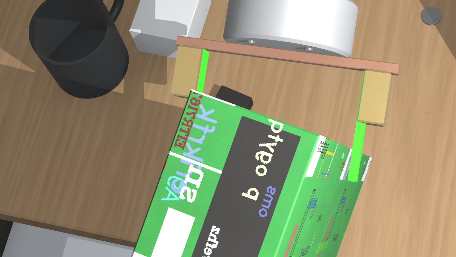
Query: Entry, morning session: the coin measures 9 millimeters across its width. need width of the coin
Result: 9 millimeters
